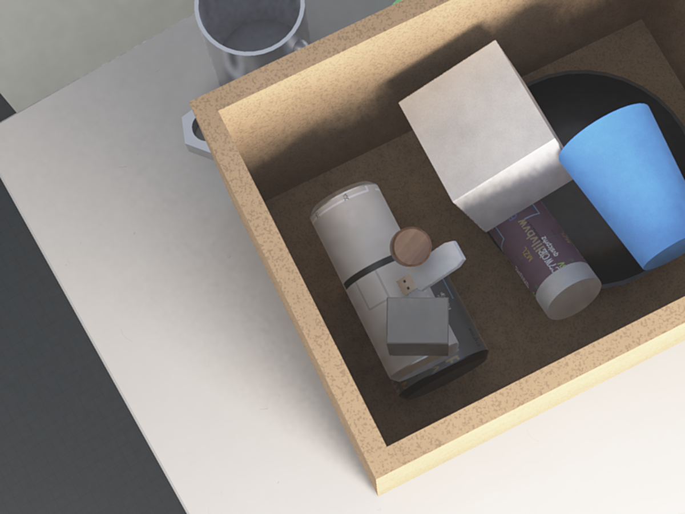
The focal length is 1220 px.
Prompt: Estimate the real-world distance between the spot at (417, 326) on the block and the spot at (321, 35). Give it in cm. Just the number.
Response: 33.6

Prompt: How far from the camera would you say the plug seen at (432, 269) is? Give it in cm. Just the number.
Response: 80.4

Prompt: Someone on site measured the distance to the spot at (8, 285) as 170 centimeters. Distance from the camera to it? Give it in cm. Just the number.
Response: 170

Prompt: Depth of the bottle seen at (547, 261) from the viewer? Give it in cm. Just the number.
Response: 83.4

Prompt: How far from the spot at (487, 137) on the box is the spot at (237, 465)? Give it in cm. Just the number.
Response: 31.9

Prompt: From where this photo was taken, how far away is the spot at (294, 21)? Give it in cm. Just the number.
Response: 98.5

